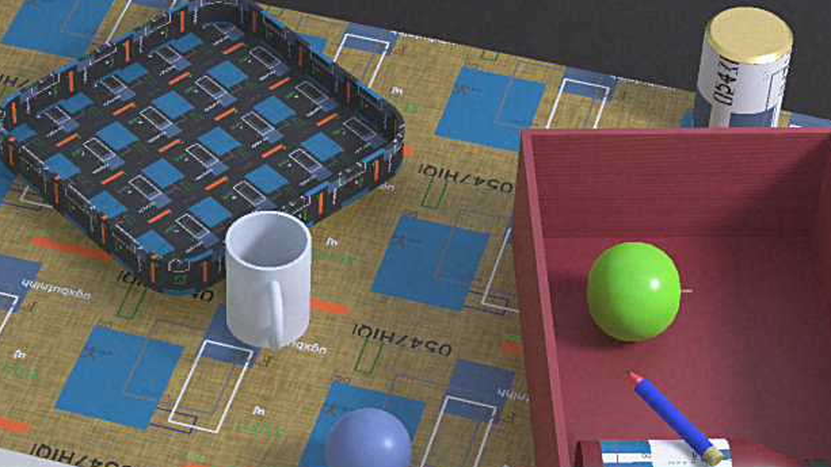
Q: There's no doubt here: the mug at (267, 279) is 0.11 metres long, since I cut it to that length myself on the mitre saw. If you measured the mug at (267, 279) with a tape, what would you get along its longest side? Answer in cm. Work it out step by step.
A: Actual span ~ 11.0 cm (from the question)
Answer: 11.0 cm
